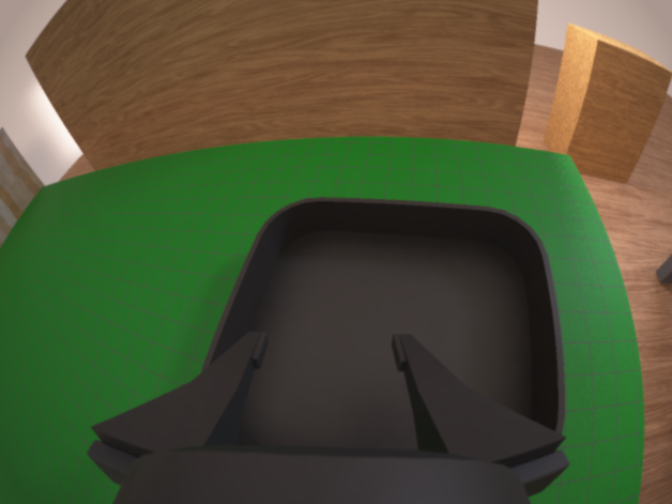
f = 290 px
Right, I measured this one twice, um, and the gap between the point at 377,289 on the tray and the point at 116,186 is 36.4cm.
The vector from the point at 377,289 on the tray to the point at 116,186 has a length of 36.4cm.
